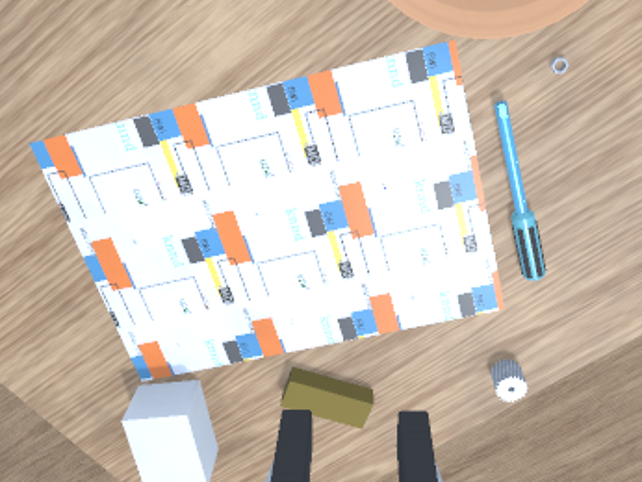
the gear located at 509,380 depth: 19.4 inches
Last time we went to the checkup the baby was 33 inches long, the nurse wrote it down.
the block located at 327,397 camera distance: 20.2 inches
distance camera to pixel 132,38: 16.2 inches
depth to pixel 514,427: 54.8 inches
